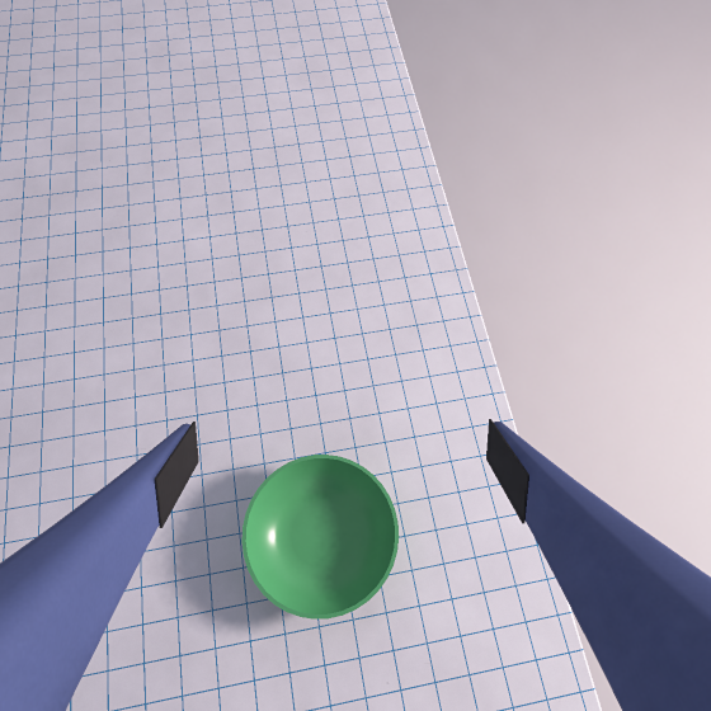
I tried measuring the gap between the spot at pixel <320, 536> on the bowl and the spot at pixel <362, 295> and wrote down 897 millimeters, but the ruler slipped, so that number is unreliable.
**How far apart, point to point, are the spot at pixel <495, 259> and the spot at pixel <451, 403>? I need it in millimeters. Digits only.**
1139

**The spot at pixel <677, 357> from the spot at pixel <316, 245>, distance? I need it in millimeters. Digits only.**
1268

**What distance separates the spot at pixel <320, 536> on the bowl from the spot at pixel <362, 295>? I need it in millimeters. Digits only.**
228

